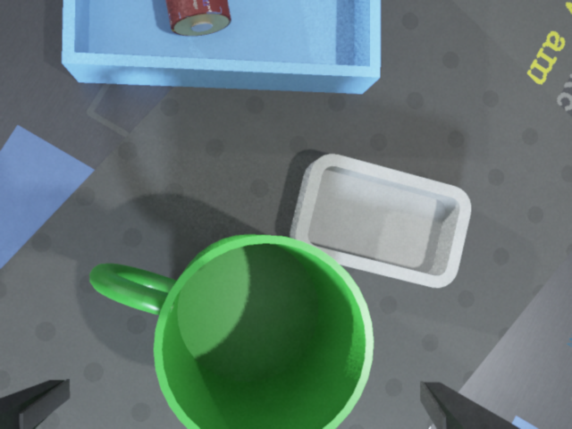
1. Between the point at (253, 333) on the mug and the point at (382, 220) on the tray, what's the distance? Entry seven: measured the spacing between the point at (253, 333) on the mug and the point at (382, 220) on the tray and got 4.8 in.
4.8 in
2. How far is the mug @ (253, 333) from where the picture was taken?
15.2 in
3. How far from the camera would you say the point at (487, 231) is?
16.4 in
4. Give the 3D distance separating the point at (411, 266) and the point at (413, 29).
6.9 in
